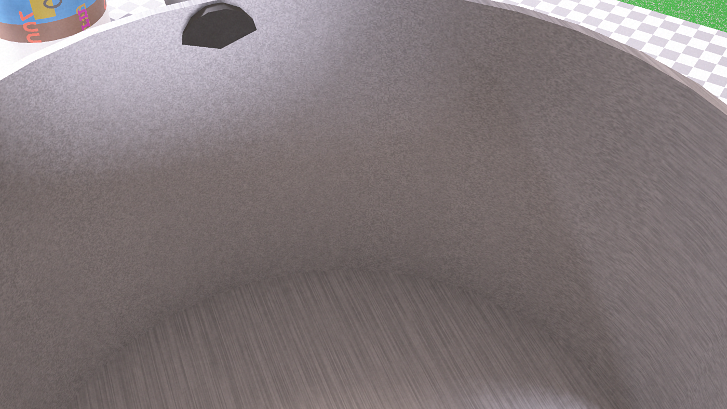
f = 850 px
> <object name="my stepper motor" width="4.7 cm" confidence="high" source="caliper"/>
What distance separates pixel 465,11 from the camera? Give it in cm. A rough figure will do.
about 23 cm
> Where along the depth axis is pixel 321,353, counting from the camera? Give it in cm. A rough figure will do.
about 28 cm
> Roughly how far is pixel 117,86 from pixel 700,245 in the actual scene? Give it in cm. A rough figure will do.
about 16 cm
